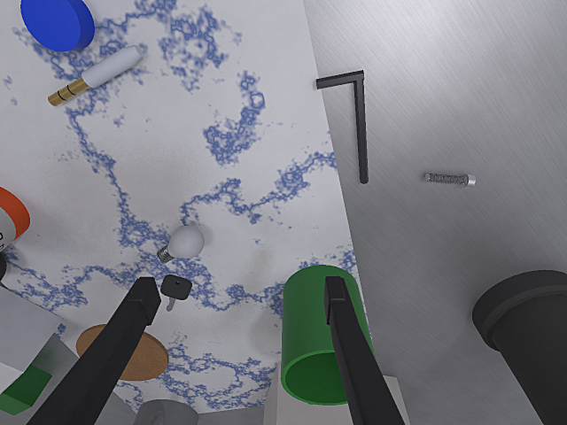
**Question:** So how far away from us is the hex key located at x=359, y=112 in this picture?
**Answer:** 19 centimeters

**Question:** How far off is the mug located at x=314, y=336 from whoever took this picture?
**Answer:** 20.5 centimeters

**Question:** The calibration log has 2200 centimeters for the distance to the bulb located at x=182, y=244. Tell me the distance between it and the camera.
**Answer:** It looks closer to 22.4 centimeters, so I'd double-check that 2200 centimeters.

